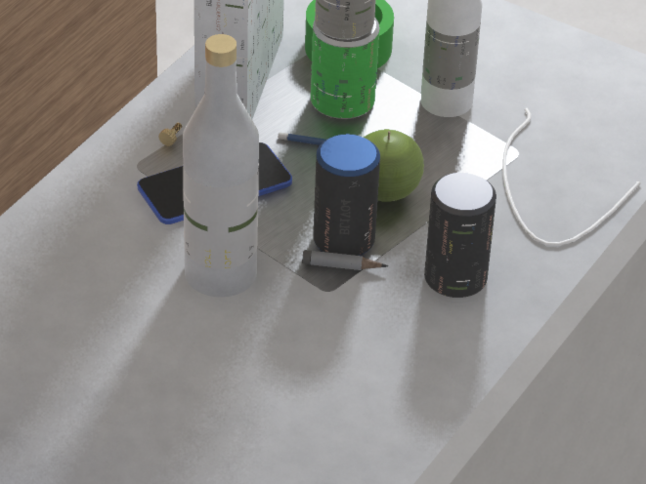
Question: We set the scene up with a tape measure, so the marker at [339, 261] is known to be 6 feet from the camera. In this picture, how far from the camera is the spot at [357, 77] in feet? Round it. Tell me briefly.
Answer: The camera is 6 feet from the spot at [357, 77].

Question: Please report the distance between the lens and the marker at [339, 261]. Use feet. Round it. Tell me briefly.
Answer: The answer is 6 feet.

